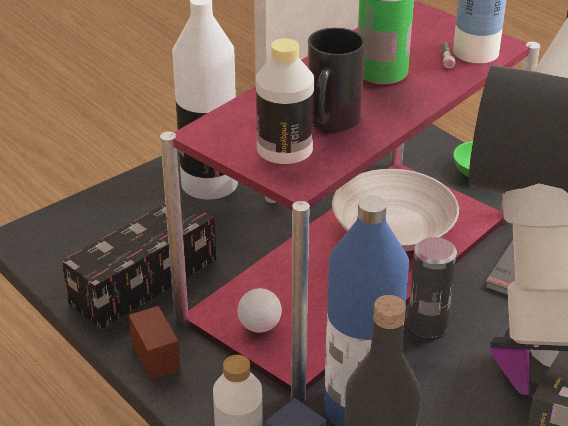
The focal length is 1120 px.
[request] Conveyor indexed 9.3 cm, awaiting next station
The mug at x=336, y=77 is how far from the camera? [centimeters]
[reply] Roughly 126.9 cm.
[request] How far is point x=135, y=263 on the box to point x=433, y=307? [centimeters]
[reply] Around 39.1 cm.
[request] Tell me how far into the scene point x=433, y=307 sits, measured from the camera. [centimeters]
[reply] Close to 142.2 cm.
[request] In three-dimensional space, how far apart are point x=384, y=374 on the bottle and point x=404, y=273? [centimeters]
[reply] Roughly 14.8 cm in a straight line.
